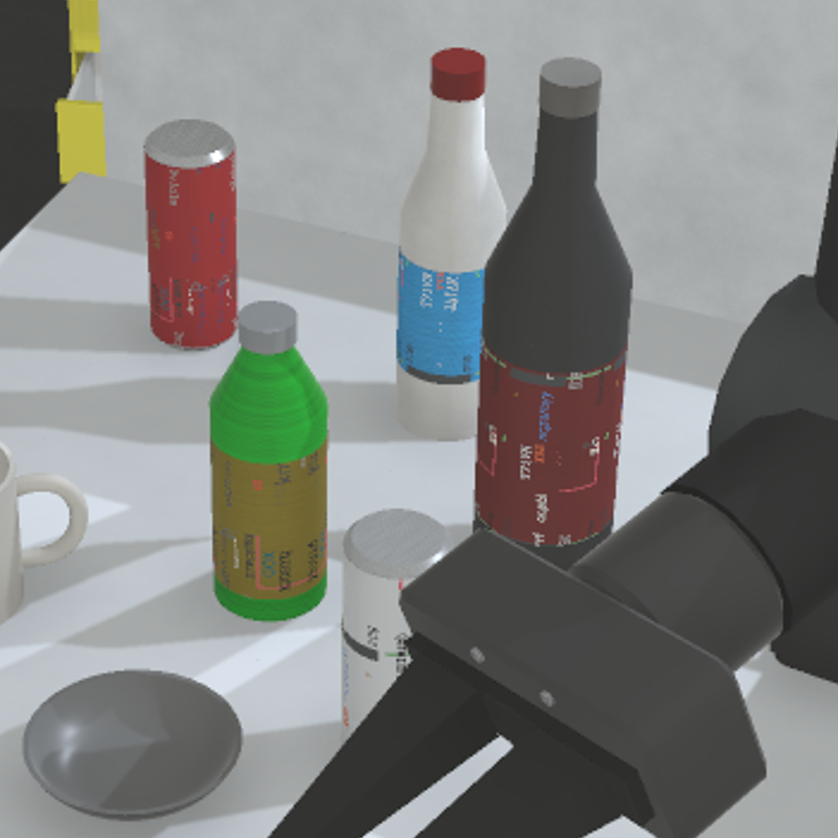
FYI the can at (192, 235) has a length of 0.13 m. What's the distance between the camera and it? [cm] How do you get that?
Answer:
True size = 13.0 cm (given)
Edge pixels: (189, 120), (193, 349)
Apparent size = √((193 − 189)² + (349 − 120)²) = 229 px
Focal length ≈ 2860 px
Distance from the camera = focal length × true size / apparent size = 2860 × 13.0 / 229 = 162.4 cm
